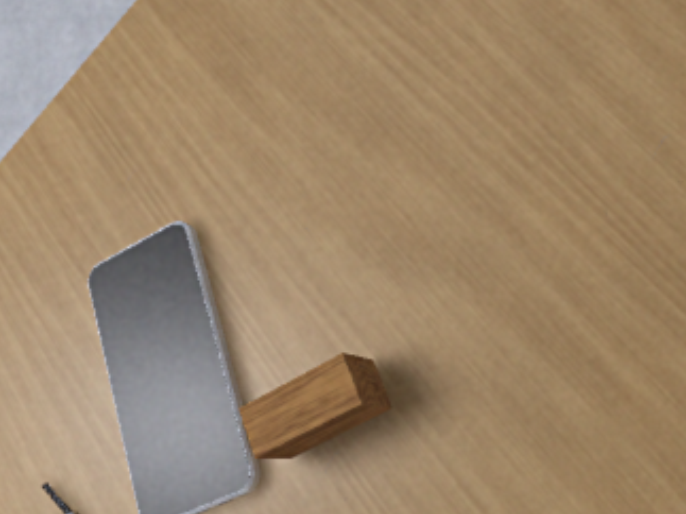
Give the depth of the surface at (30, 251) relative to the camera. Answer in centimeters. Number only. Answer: 53.2
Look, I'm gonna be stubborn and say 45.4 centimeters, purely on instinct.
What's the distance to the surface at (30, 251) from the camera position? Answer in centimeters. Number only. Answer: 53.2
